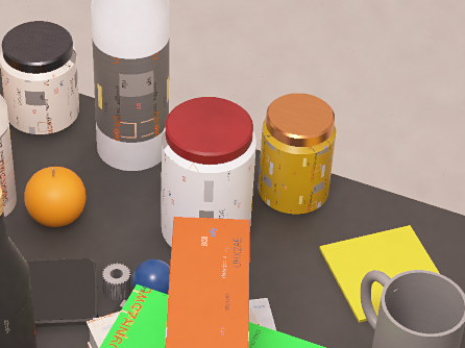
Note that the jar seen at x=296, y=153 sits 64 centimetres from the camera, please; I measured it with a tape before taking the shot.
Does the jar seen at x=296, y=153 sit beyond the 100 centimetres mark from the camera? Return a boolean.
False
